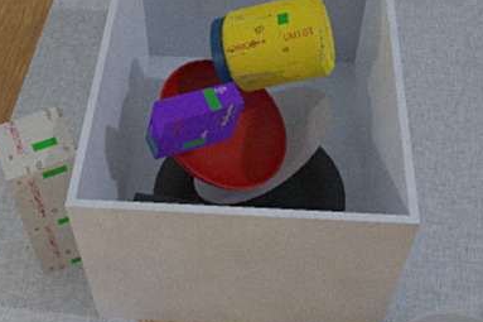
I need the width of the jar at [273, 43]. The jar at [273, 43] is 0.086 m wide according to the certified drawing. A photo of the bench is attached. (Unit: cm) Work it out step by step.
Real span = 8.6 cm (your figure)
No estimate is needed, so the answer is 8.6 cm.
